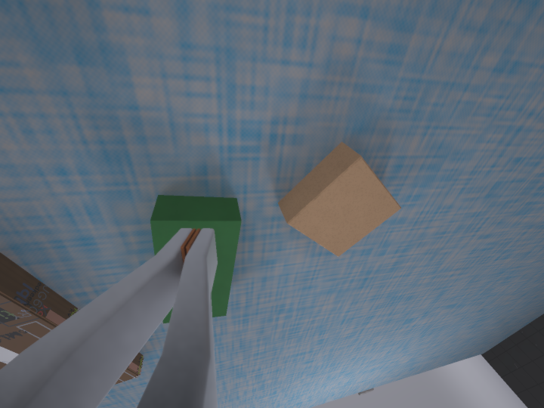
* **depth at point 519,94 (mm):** 155
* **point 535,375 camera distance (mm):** 636
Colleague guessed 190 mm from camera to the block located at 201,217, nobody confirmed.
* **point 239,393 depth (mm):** 388
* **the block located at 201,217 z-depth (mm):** 125
